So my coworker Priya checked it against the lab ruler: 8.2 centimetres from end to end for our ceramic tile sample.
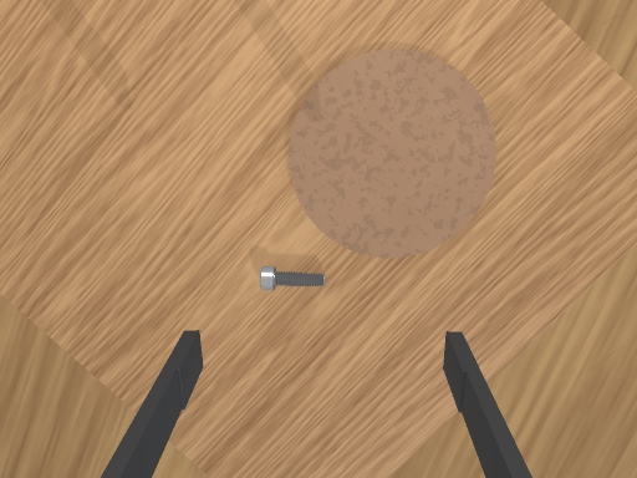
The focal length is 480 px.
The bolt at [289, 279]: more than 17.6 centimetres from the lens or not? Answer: Yes
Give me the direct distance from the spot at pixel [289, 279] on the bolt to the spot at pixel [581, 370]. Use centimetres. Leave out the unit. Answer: 16.1
